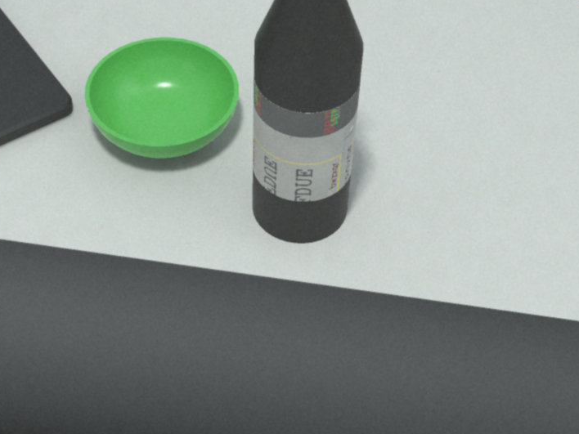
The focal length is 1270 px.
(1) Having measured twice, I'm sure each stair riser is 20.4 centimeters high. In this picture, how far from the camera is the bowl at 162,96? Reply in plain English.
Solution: The range from the camera to the bowl at 162,96 is 85.4 centimeters.
